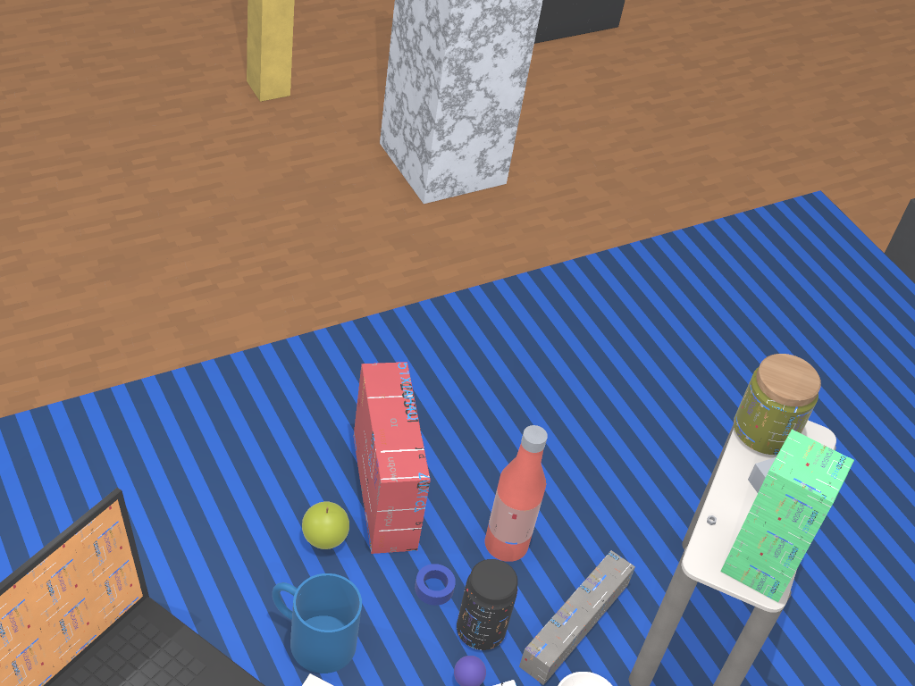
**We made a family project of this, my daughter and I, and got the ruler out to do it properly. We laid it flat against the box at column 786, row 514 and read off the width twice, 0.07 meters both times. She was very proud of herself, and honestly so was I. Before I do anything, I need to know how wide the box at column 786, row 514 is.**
0.07 meters

